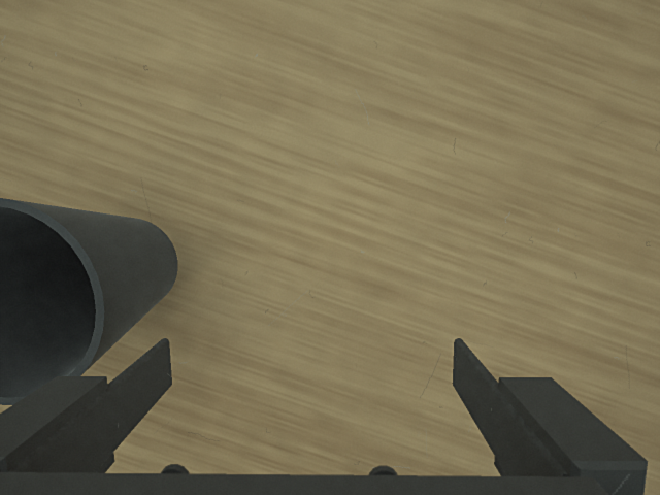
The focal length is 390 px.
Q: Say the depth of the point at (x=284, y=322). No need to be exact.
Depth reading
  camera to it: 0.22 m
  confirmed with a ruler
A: 0.22 m
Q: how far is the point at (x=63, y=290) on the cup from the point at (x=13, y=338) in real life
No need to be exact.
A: 0.04 m
